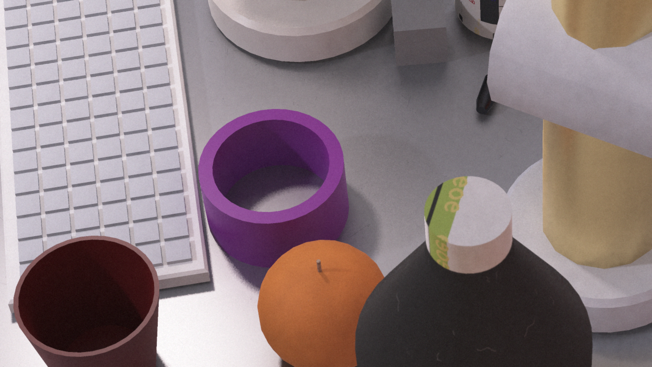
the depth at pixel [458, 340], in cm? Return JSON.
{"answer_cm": 72.6}
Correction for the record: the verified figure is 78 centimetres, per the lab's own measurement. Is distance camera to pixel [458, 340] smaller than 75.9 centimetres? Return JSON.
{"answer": false}
